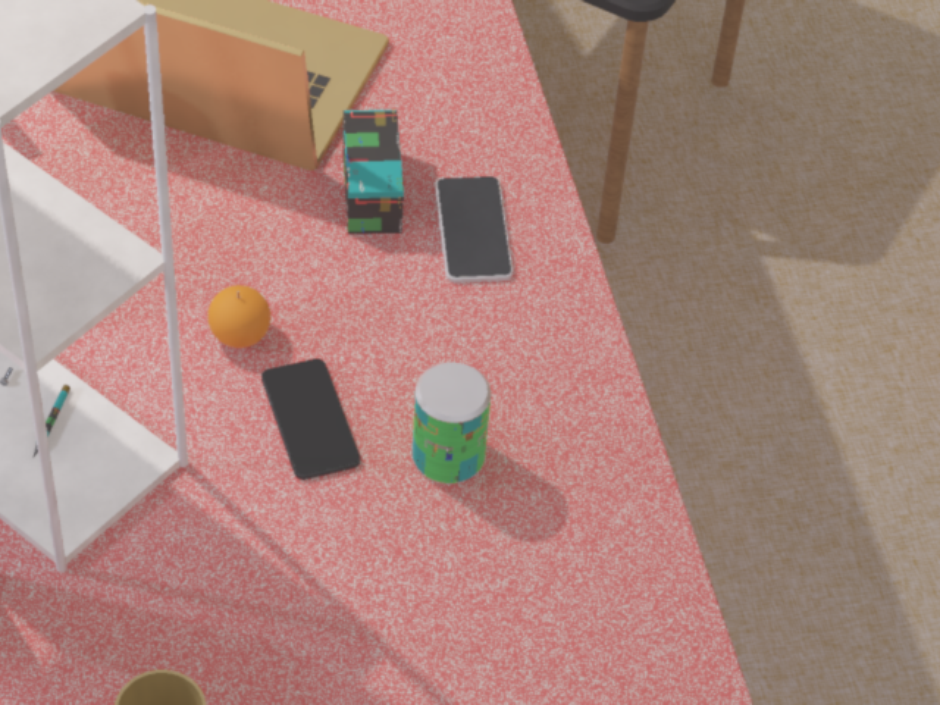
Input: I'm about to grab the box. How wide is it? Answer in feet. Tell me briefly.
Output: 0.2 ft
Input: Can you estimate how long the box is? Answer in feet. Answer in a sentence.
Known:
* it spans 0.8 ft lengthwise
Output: The stated value is 0.8 ft.
